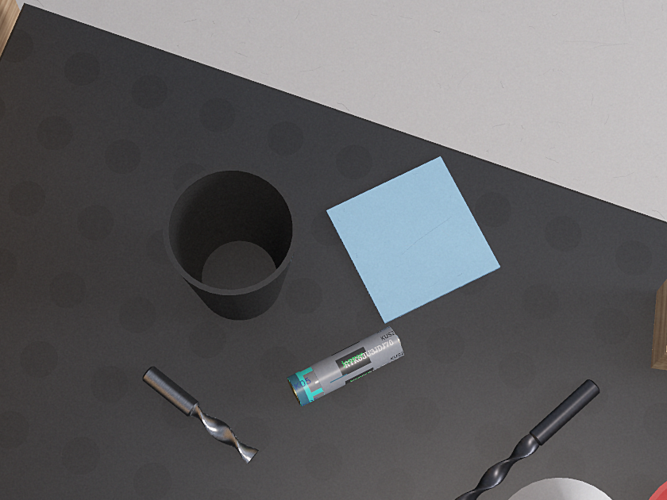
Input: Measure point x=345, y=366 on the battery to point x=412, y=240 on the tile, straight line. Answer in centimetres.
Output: around 8.8 cm
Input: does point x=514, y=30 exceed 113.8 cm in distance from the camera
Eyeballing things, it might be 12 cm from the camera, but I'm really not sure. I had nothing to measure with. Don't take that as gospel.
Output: yes
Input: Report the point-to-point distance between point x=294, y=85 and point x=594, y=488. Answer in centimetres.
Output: around 117.3 cm
